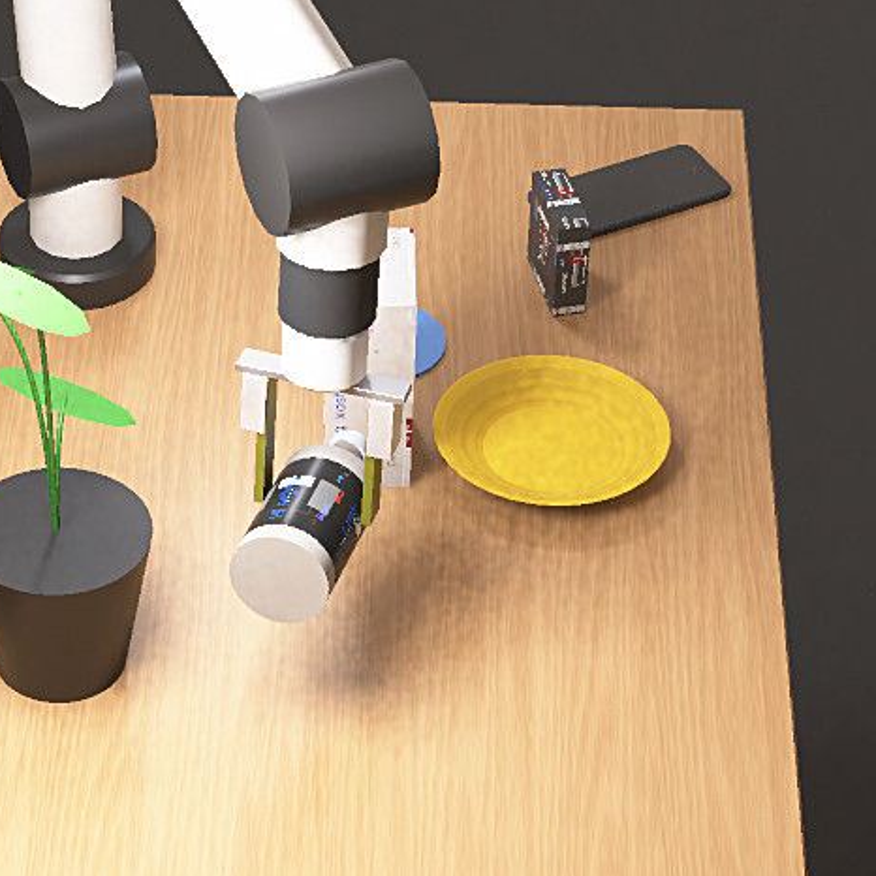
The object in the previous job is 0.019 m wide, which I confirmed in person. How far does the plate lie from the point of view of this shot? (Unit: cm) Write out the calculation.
Physical span ≈ 17.3 cm
Edges: (435, 430), (670, 430)
Apparent span = 670 − 435 = 235 px
Focal length ≈ 3860 px
Depth = focal length × physical span ÷ apparent span = 3860 × 17.3 ÷ 235 = 284.2 cm
